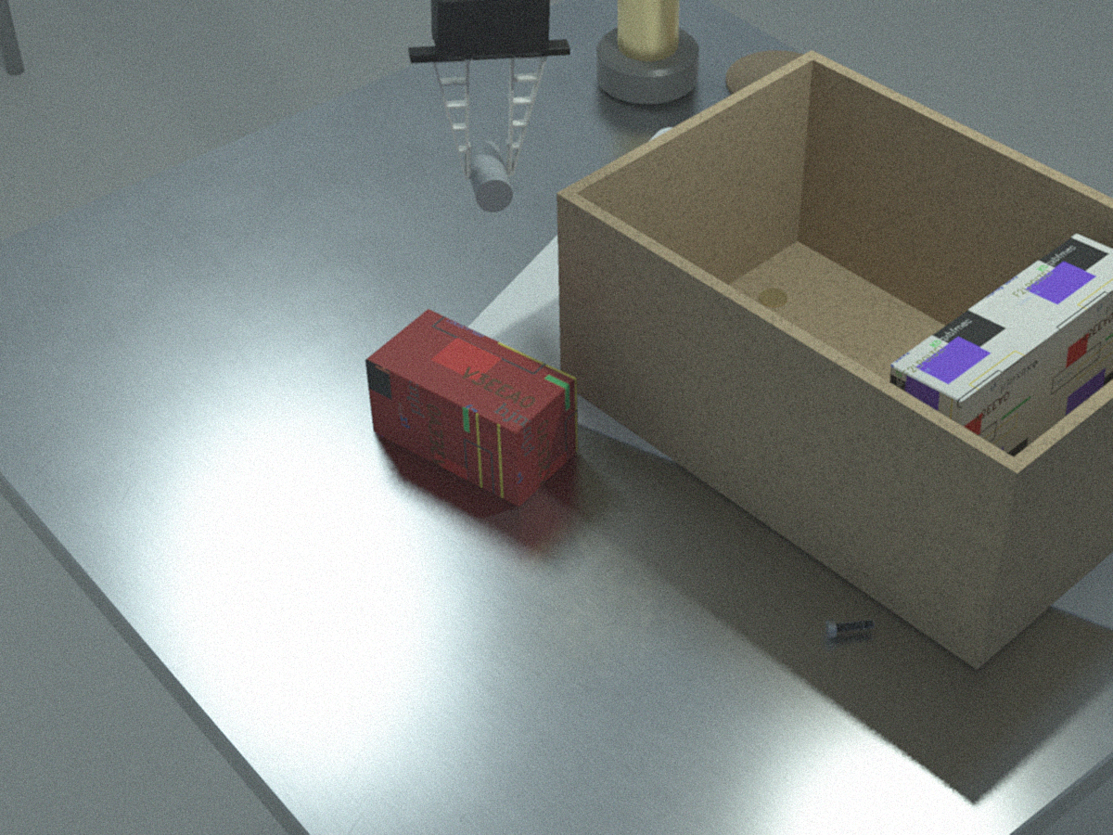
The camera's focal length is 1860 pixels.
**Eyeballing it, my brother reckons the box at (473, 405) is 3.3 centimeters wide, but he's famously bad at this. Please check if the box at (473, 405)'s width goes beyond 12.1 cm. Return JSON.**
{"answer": false}

